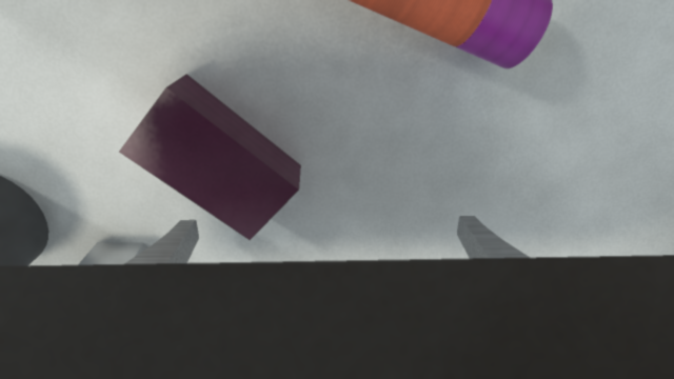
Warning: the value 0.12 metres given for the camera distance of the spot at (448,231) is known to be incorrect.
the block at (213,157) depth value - 0.1 metres
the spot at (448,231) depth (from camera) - 0.135 metres
